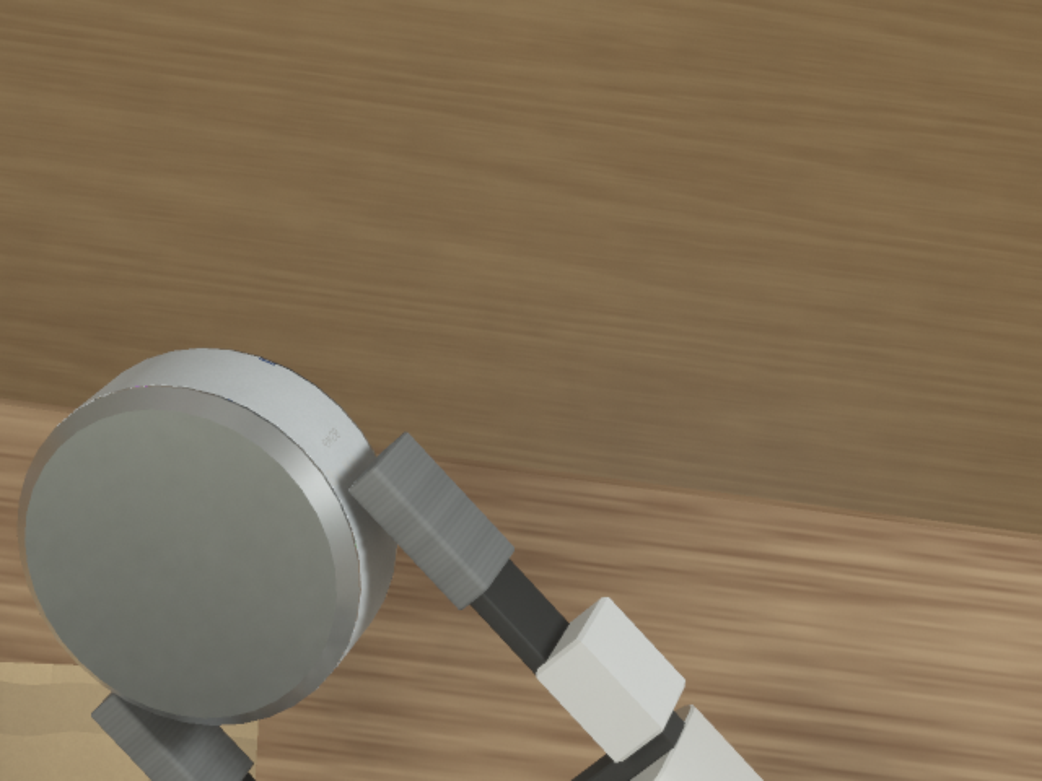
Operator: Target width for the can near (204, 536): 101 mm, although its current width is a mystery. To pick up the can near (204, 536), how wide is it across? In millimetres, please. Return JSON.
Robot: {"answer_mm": 87}
